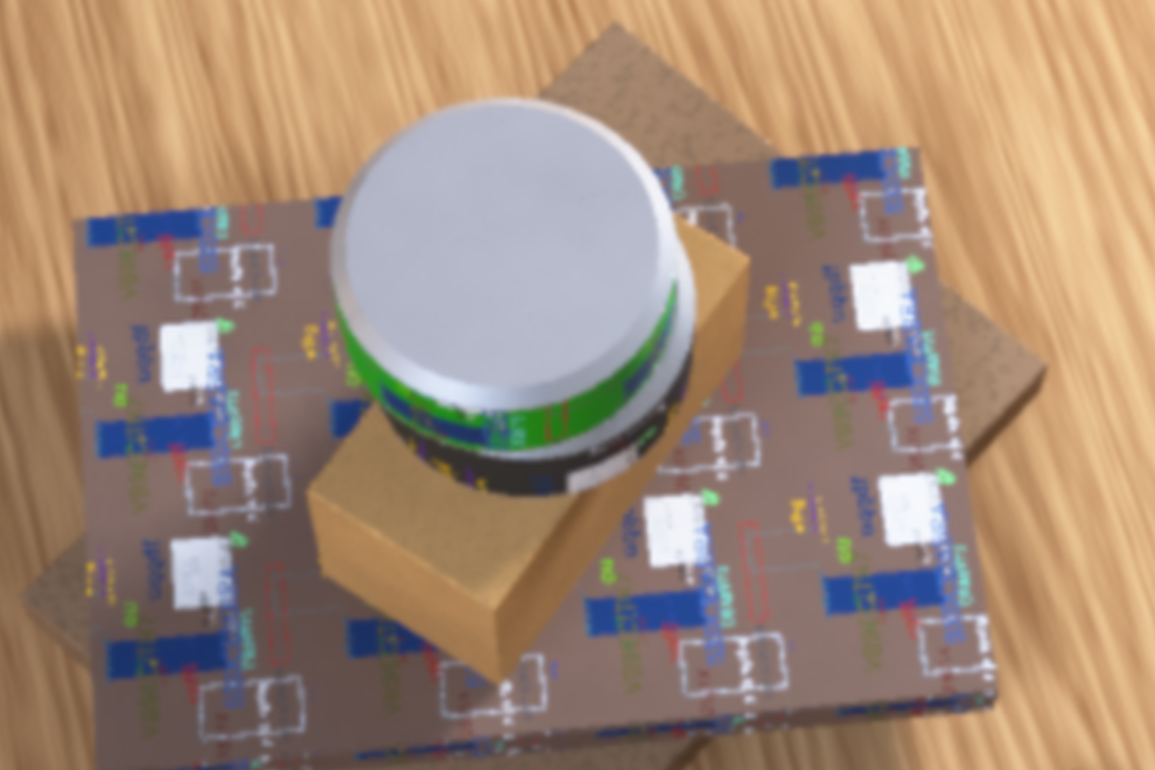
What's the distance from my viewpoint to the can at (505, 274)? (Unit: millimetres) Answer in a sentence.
The camera is separated from the can at (505, 274) by 840 millimeters.
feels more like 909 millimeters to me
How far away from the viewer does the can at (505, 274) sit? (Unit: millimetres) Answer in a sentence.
Measured from the camera, the can at (505, 274) is 840 millimeters away.
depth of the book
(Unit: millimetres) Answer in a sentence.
Measured from the camera, the book is 948 millimeters away.
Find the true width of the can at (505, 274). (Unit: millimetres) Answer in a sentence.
The span of the can at (505, 274) from edge to edge is 83 millimeters.
